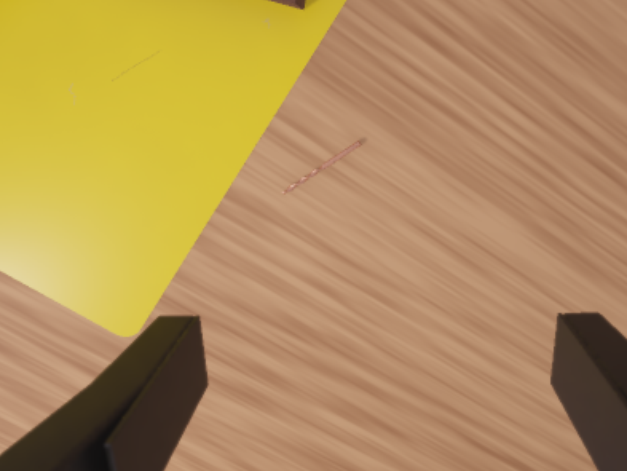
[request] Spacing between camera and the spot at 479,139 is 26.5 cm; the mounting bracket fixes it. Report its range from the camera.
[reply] The distance between the lens and the spot at 479,139 is 26.5 cm.
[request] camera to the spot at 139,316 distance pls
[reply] Along the camera's viewing axis, the spot at 139,316 is 32.3 cm out.
